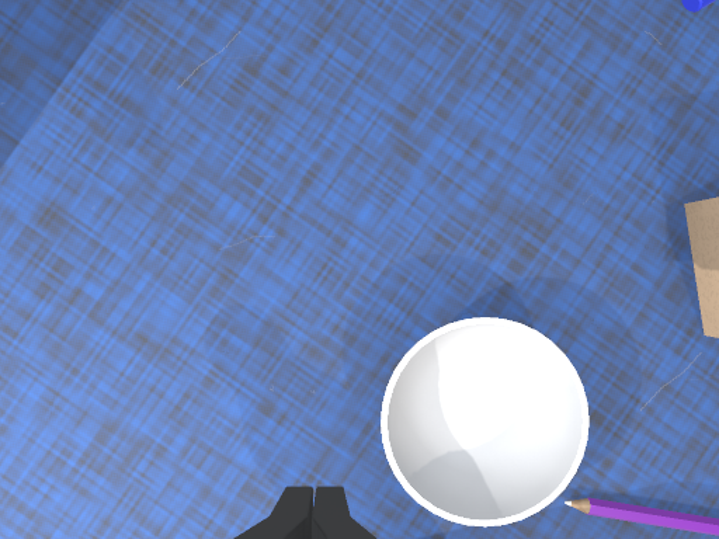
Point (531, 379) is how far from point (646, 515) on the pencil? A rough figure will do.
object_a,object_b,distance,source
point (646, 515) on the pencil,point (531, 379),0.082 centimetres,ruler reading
That 0.082 centimetres doesn't fit this picture. I'd estimate 9 centimetres.
